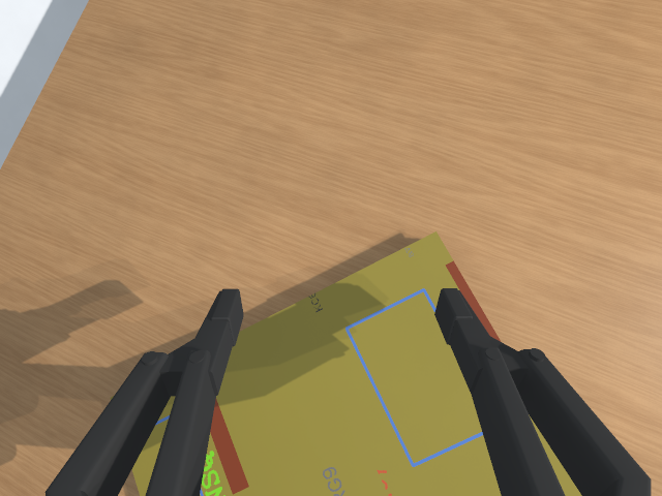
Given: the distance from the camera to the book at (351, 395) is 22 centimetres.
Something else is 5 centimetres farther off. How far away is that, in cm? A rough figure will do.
27 centimetres
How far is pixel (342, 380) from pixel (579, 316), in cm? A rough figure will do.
roughly 17 centimetres
